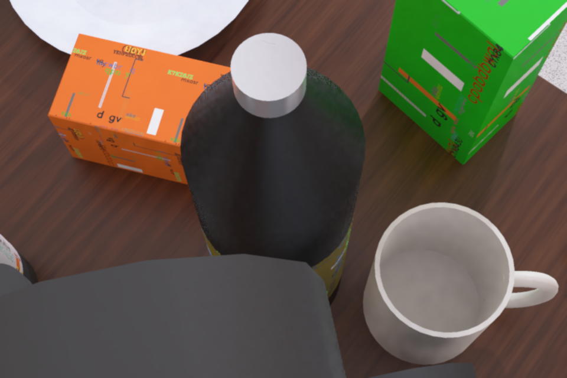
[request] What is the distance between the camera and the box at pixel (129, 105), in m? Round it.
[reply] 0.61
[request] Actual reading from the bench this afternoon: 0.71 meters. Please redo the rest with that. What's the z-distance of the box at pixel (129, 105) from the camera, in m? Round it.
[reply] 0.71
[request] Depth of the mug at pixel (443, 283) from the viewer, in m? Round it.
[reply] 0.74
